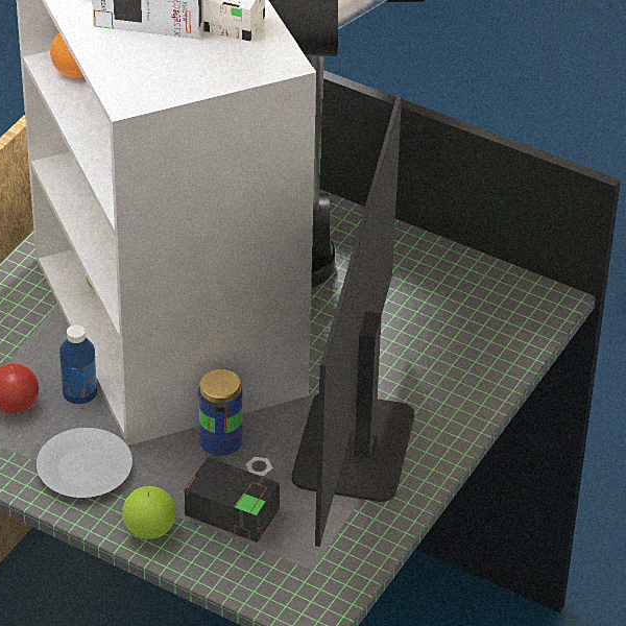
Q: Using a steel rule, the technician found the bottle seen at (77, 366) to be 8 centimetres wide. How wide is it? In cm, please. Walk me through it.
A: Physical size ≈ 8.0 cm (as stated)
No estimate is needed, so the answer is 8.0 cm.
